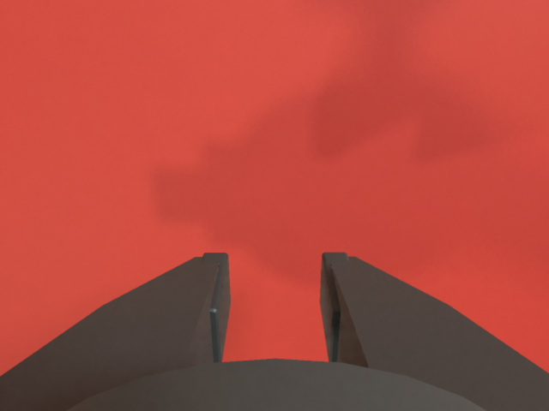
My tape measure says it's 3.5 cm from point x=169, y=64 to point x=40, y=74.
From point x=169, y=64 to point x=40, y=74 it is 3.5 cm.
